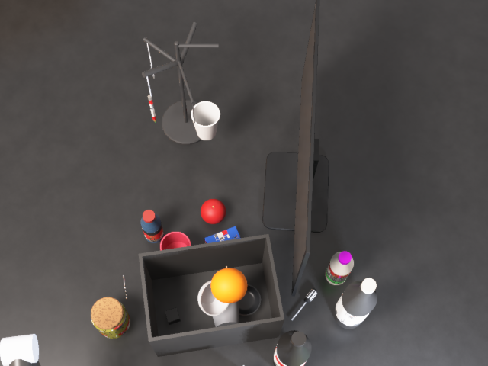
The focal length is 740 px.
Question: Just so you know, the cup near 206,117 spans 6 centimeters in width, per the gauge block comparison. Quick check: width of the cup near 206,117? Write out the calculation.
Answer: Actual size = 6.0 cm (given)
No estimate is needed, so the answer is 6.0 cm.
